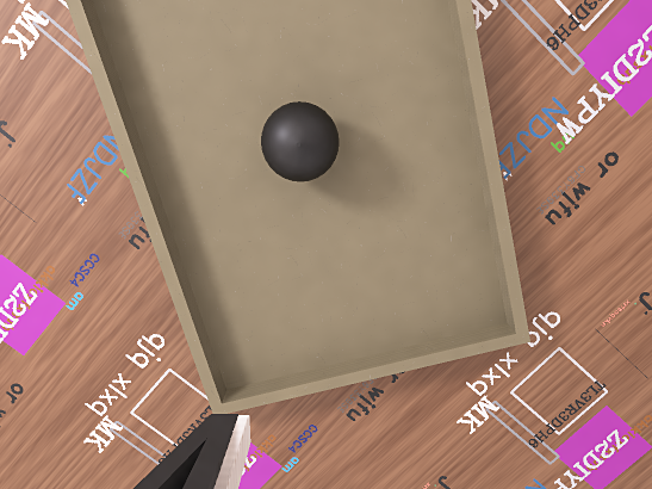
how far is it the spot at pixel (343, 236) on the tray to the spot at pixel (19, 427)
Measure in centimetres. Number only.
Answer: 25.9
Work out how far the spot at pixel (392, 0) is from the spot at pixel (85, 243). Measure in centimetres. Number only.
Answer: 23.1
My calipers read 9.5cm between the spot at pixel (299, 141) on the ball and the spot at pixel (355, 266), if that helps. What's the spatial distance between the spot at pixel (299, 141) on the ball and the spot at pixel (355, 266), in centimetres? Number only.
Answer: 9.5
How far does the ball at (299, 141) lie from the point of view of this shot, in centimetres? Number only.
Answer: 29.5
